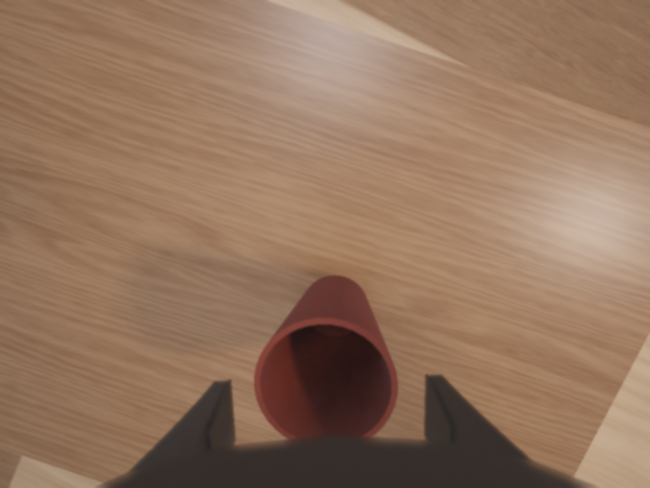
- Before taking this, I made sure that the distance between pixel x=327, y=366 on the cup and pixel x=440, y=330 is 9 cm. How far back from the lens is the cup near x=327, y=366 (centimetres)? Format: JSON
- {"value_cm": 27.1}
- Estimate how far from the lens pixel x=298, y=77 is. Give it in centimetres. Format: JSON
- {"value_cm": 27.9}
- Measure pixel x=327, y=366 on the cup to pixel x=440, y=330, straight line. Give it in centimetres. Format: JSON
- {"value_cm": 9}
